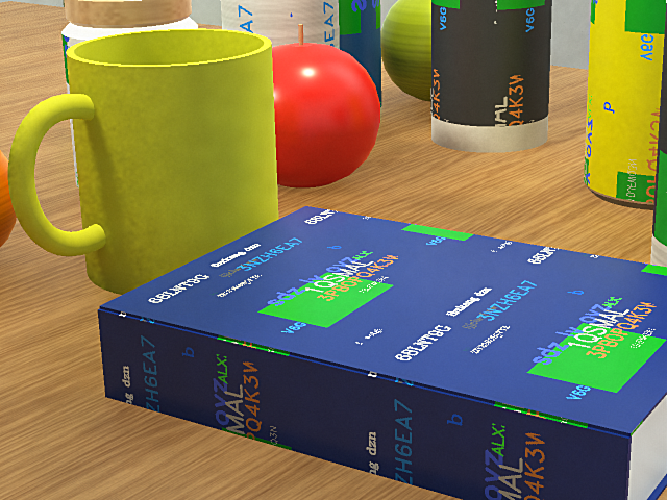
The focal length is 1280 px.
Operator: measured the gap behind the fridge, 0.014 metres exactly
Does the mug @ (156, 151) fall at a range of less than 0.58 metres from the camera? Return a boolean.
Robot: true
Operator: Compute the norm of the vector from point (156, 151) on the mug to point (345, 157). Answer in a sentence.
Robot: The distance is about 0.156 metres.
